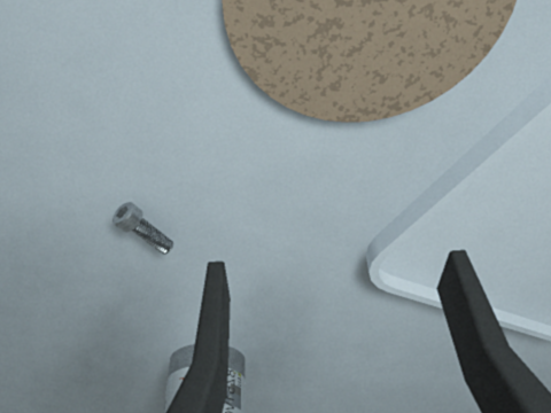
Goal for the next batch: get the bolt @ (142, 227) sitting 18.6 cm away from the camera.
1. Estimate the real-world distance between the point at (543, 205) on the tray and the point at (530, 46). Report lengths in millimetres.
90 millimetres.
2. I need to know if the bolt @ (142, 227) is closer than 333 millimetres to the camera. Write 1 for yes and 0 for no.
1
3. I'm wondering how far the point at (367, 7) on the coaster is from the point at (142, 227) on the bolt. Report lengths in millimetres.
136 millimetres.
